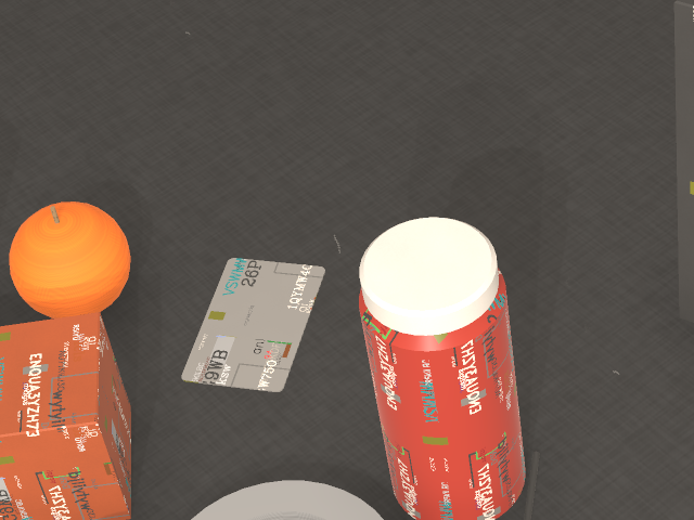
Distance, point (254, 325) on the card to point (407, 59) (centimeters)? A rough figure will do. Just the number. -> 22
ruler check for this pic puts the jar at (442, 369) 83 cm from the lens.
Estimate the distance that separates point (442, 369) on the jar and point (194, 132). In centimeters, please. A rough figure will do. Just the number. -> 35
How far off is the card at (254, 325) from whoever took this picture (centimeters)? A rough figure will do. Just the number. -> 102
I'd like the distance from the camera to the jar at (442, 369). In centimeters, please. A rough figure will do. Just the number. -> 83
